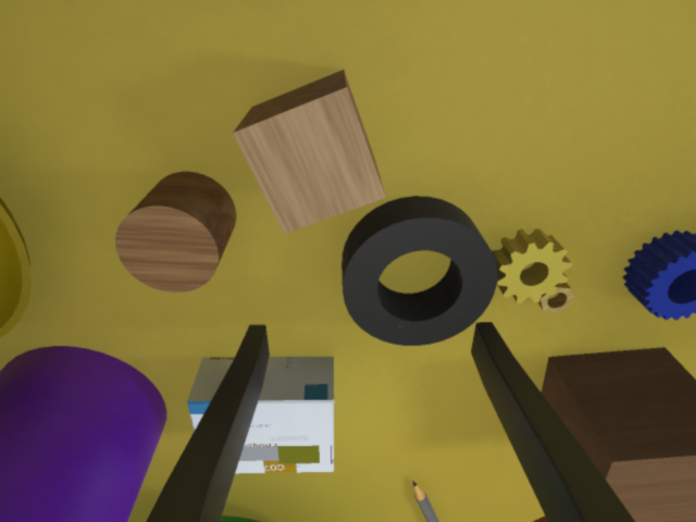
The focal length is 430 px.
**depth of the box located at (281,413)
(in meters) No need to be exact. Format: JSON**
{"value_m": 0.18}

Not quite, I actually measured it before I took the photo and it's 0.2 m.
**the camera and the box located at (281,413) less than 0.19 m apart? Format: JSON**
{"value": false}

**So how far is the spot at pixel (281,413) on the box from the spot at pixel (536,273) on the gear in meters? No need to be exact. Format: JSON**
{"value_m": 0.13}

